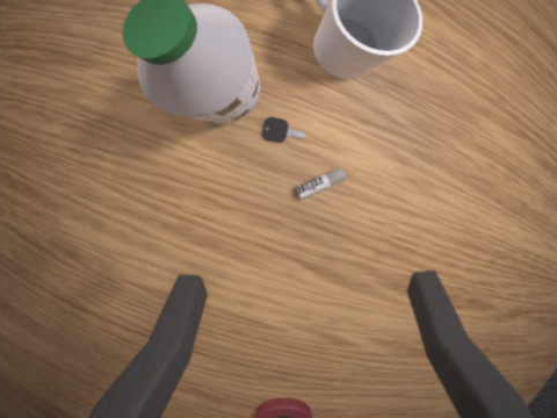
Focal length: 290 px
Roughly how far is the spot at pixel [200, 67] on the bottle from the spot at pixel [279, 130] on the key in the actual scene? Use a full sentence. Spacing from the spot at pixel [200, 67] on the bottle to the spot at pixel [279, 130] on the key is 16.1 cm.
The segment joining the spot at pixel [200, 67] on the bottle and the spot at pixel [279, 130] on the key has a length of 16.1 cm.
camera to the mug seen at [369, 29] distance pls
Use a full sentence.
The depth of the mug seen at [369, 29] is 25.4 cm.
